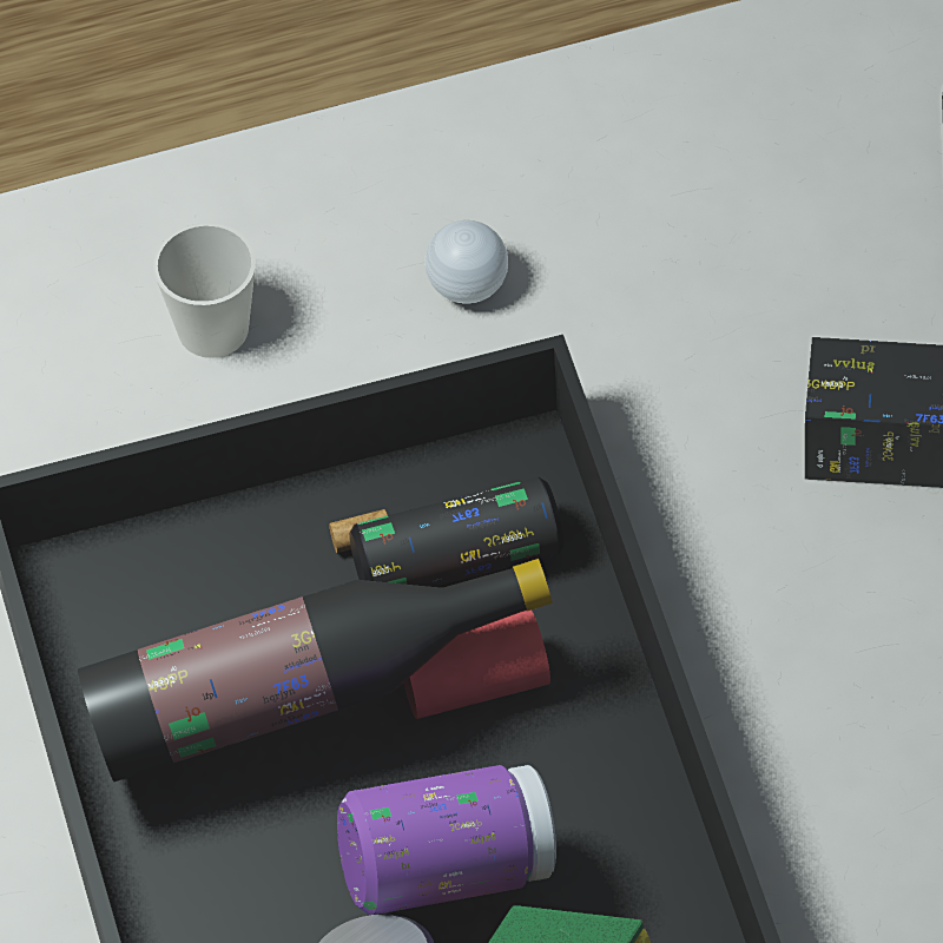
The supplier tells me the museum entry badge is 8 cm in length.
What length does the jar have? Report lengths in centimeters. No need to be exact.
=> 13 cm
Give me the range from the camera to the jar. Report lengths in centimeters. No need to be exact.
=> 366 cm
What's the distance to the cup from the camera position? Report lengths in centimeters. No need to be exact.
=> 401 cm
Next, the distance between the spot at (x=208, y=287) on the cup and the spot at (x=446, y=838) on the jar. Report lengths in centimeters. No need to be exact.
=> 53 cm
